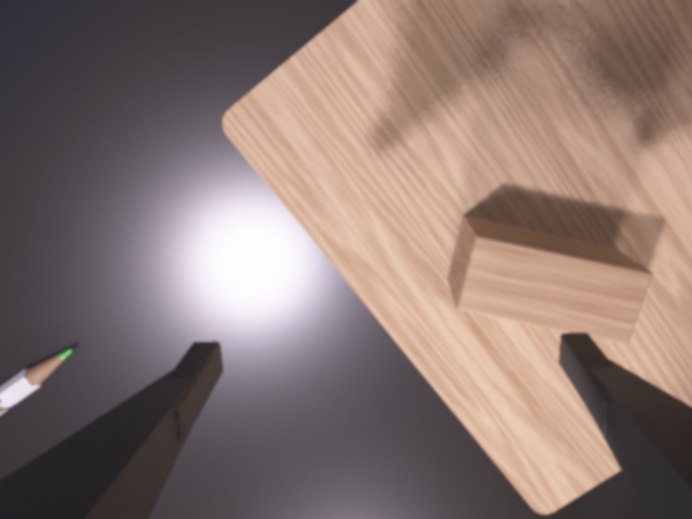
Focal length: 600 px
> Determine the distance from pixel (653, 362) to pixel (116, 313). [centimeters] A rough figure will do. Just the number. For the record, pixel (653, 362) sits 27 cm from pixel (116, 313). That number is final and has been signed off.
27
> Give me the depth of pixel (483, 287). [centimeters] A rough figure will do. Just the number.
24
